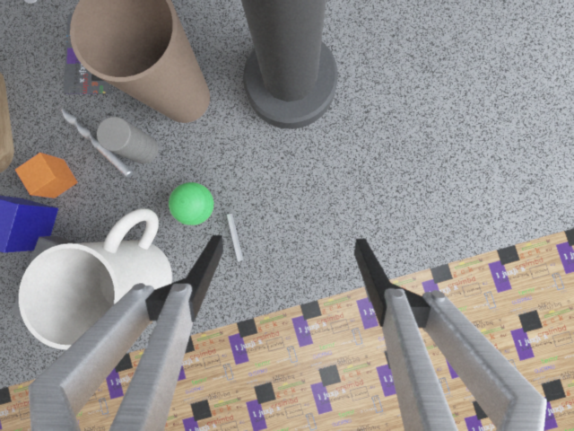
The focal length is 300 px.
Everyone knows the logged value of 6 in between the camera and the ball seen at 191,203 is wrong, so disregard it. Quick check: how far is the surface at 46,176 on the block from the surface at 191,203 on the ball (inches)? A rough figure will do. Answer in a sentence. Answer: The distance is about 6 in.
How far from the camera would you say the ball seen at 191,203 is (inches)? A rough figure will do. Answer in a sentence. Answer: It's roughly 10 in from the lens.
